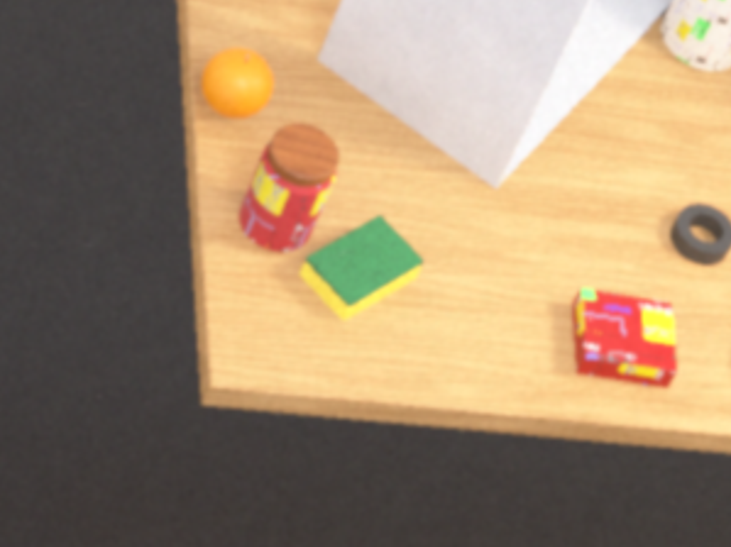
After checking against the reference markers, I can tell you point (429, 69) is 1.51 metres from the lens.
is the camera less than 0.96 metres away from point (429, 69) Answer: No
